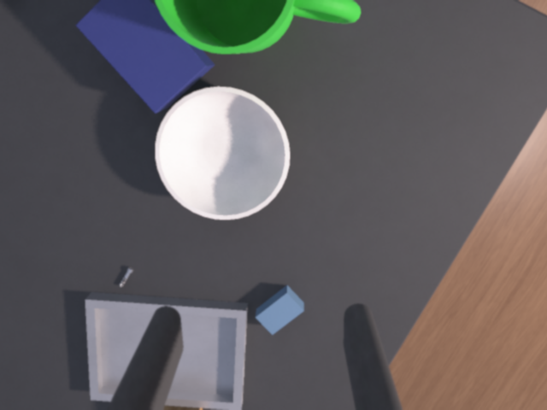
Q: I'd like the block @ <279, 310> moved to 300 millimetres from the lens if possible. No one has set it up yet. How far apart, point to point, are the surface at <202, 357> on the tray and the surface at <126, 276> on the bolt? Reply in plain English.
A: They're about 91 millimetres apart.
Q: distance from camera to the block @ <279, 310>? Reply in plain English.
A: It's roughly 386 millimetres from the lens.
